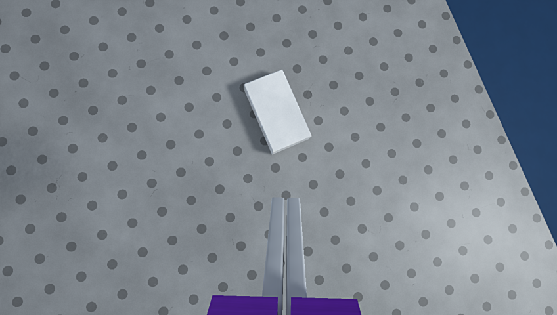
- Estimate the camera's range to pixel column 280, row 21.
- The z-distance from the camera to pixel column 280, row 21 is 37.7 cm.
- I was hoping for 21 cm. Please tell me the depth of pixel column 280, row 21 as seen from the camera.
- The distance from the camera to pixel column 280, row 21 is 37.7 cm.
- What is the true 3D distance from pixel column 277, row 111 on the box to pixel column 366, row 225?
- The Euclidean distance from pixel column 277, row 111 on the box to pixel column 366, row 225 measures 16 cm.
